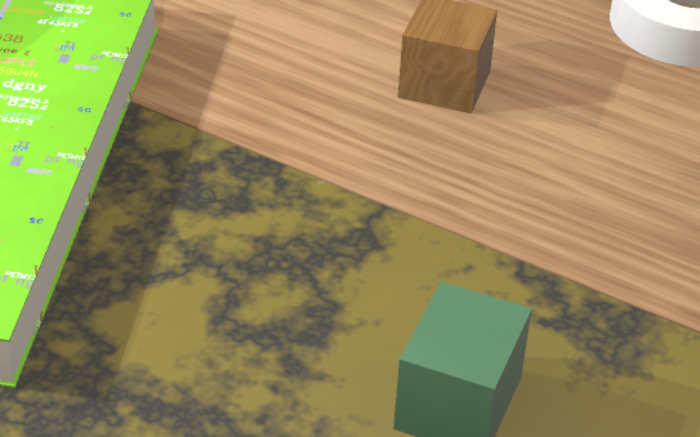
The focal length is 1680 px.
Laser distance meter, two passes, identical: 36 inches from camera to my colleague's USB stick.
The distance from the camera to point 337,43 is 29.5 inches.
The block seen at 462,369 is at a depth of 21.8 inches.
